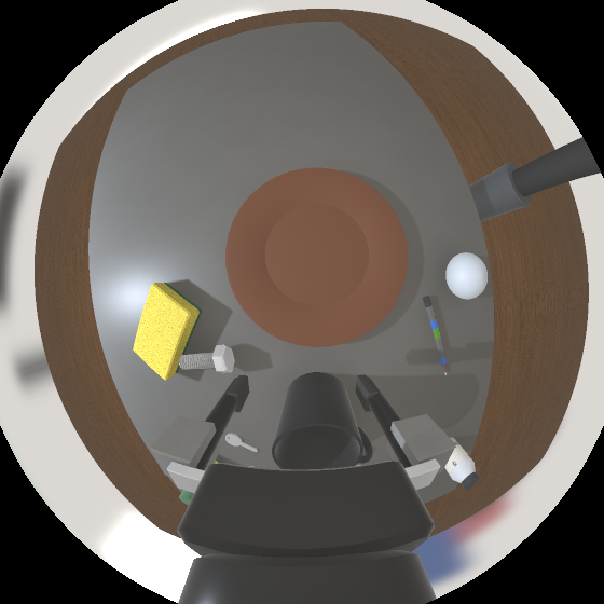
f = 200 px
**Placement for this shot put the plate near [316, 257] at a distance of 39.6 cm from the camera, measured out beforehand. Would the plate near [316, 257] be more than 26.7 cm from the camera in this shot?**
yes

